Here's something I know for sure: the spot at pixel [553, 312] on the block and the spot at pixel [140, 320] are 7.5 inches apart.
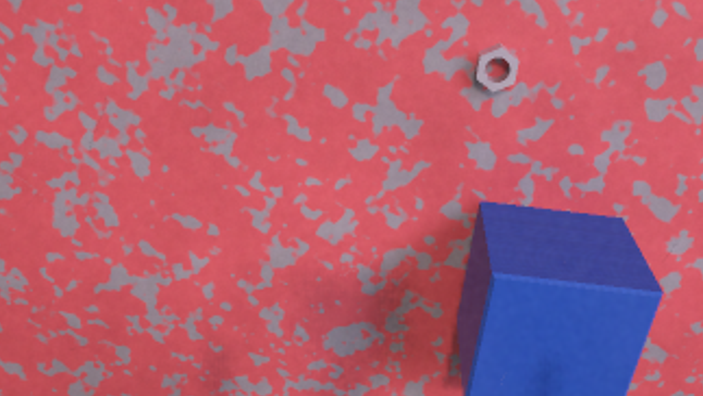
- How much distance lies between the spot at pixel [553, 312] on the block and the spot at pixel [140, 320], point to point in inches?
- 7.5 inches
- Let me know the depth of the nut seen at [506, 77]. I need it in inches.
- 10.2 inches
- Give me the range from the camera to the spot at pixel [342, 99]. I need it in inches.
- 10.8 inches
